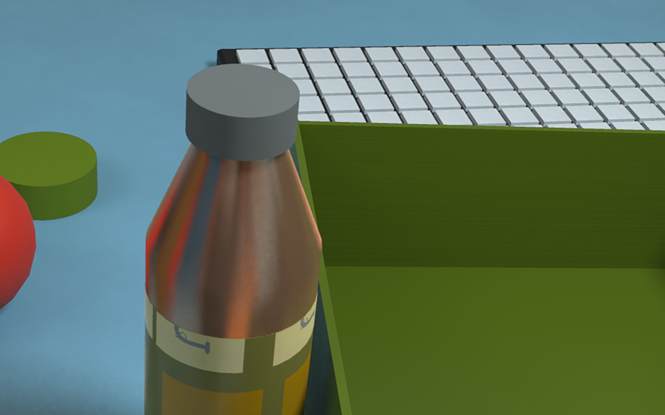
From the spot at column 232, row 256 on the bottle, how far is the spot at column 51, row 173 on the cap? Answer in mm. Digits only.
237
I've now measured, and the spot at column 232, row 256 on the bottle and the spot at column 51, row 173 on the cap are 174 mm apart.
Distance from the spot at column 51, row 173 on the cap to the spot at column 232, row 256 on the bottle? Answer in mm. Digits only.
174
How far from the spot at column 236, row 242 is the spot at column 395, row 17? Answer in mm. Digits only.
342
